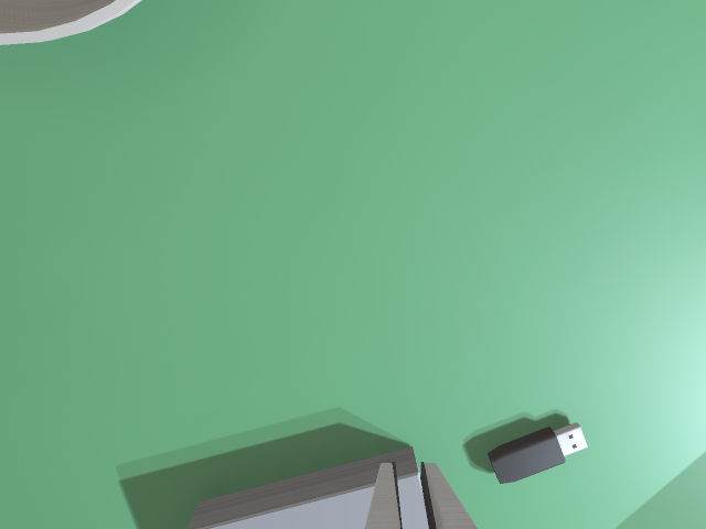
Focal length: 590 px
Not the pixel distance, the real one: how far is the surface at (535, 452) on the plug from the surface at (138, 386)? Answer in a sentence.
The 3D distance between the surface at (535, 452) on the plug and the surface at (138, 386) comes to 160 mm.

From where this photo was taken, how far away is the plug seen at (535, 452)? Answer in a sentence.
Seen from the camera, the plug seen at (535, 452) lies at a depth of 233 mm.

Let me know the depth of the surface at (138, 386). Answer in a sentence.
Relative to the camera, the surface at (138, 386) sits at a depth of 232 mm.

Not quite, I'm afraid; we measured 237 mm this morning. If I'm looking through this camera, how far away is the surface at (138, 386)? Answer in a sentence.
The camera depth at the surface at (138, 386) is 237 mm.

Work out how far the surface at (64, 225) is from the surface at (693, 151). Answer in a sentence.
Measured point to point, the surface at (64, 225) and the surface at (693, 151) are 242 mm apart.

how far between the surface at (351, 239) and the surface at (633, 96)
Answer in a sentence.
Between the surface at (351, 239) and the surface at (633, 96), the distance is 119 mm.

